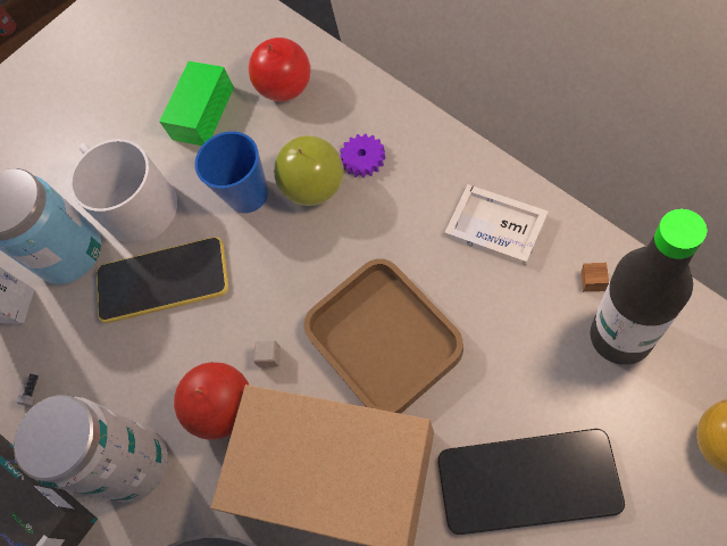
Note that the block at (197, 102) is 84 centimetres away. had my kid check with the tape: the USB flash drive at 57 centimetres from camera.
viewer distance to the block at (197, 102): 84 centimetres
